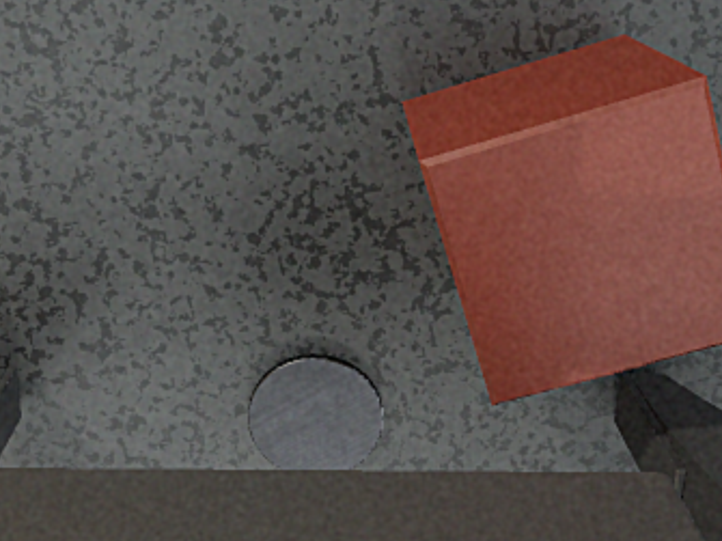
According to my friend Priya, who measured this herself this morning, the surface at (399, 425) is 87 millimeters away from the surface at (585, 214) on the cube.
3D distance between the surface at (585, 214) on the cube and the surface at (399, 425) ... 87 millimeters
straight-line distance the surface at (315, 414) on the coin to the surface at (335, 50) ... 83 millimeters
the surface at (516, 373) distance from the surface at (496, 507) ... 45 millimeters
